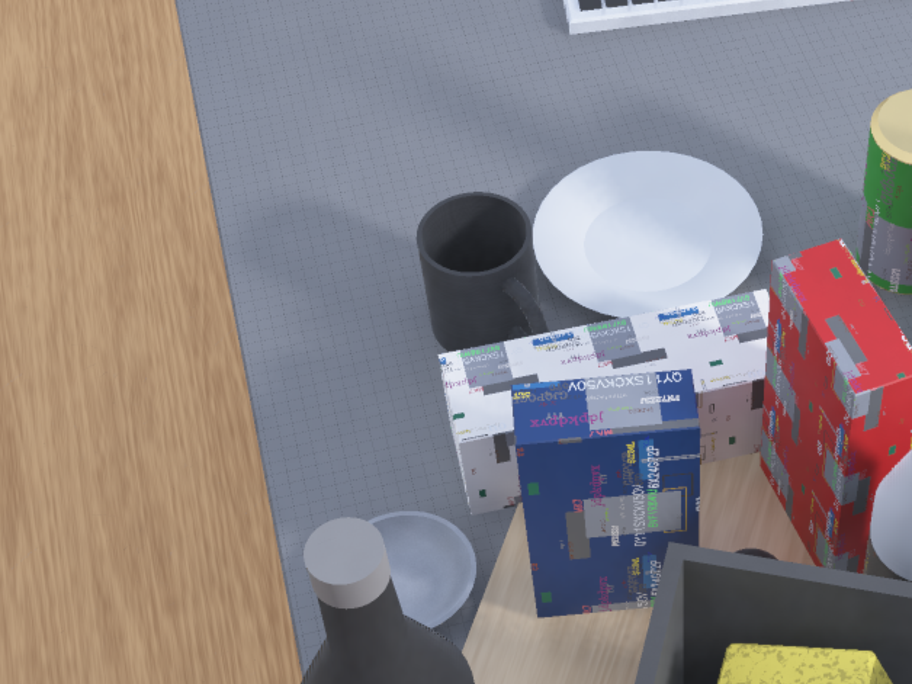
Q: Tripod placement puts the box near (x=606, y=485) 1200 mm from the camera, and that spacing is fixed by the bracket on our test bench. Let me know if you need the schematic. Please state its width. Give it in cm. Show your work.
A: Distance: about 120.0 cm (as stated)
Opposite edges: (523, 501), (699, 485)
Apparent size = sqrt((699 - 523)^2 + (501 - 485)^2) = 177 px
Focal length: about 1780 px
Physical size = distance * apparent size / focal length = 120.0 * 177 / 1780 = 11.9 cm
